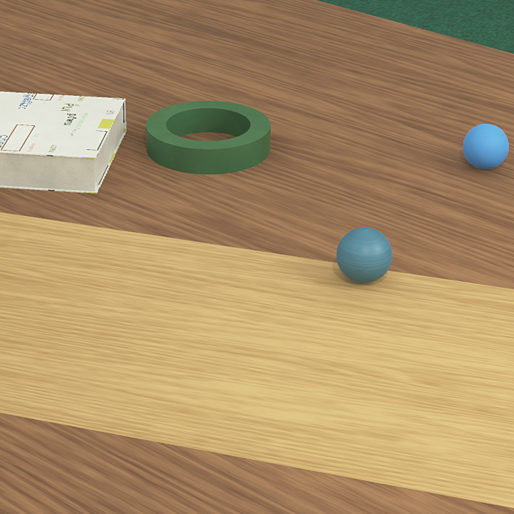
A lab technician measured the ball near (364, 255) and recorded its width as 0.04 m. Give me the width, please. 0.04 m
